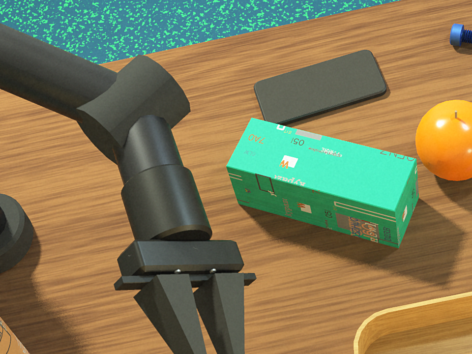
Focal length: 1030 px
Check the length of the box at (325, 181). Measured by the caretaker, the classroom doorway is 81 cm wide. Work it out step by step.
Distance ≈ 104.6 cm
Edges: (232, 154), (415, 205)
Size in pixels = sqrt((415 - 232)^2 + (205 - 154)^2) = 190 px
Real size = distance * size in pixels / focal length = 104.6 * 190 / 1030 = 19.3 cm
